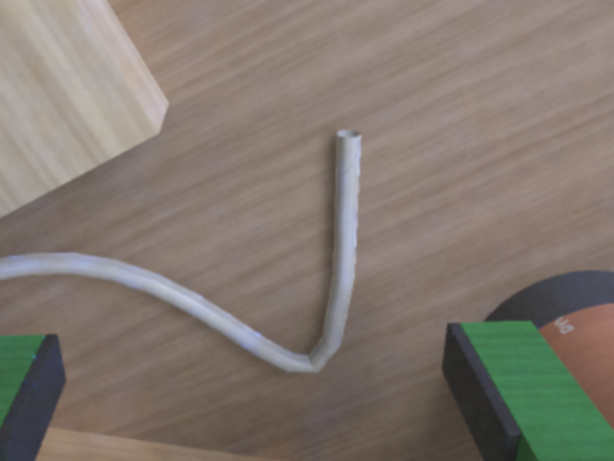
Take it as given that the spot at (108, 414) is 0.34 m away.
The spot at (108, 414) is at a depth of 0.34 m.
